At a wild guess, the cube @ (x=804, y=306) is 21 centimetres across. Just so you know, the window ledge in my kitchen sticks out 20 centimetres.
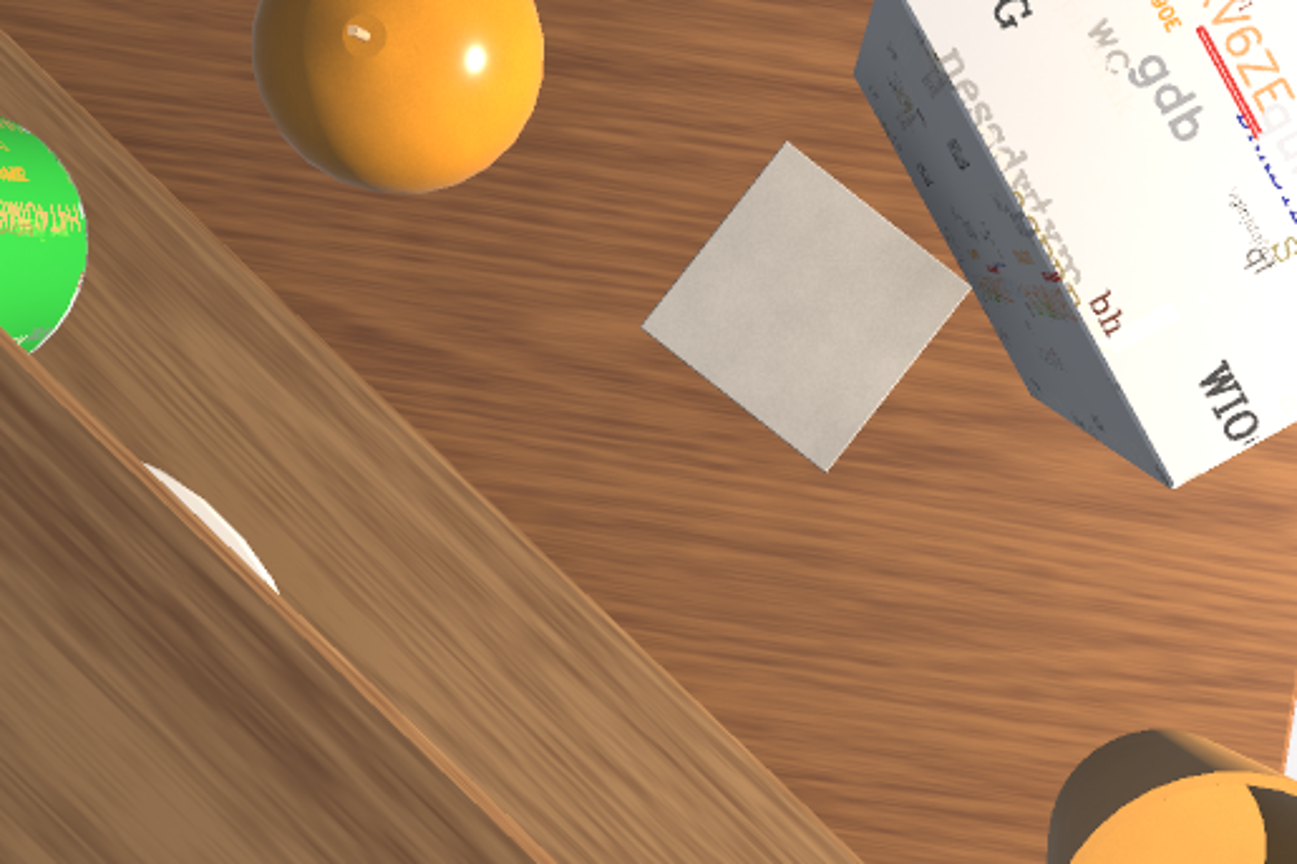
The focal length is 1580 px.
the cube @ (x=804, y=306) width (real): 6 centimetres.
